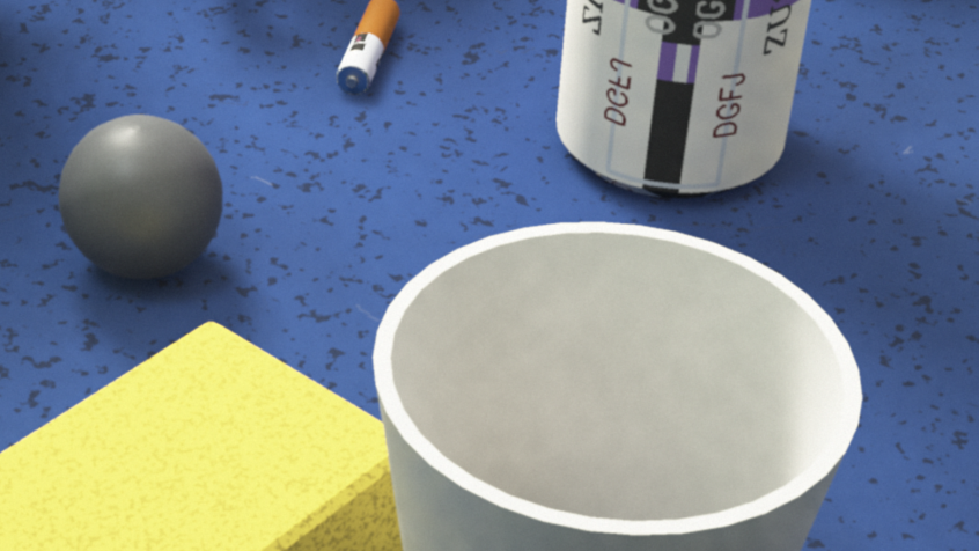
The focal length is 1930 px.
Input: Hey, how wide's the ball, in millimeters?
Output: 42
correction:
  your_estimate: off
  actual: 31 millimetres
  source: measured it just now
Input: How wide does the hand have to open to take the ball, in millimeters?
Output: 31
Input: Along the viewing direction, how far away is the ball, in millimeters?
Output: 361
